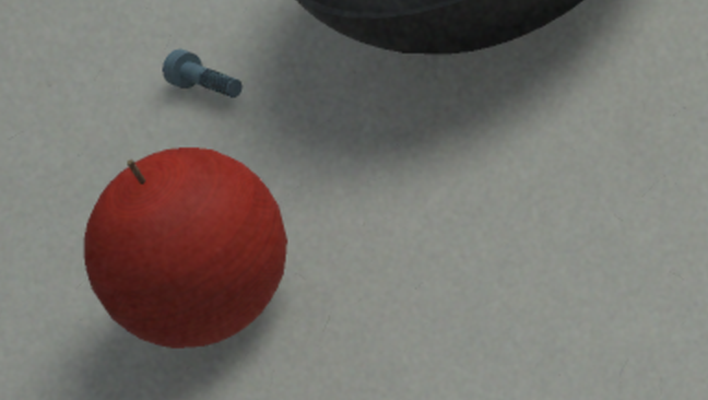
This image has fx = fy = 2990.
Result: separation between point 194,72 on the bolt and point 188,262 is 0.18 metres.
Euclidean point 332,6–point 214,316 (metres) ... 0.17
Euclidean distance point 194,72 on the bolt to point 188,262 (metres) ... 0.18
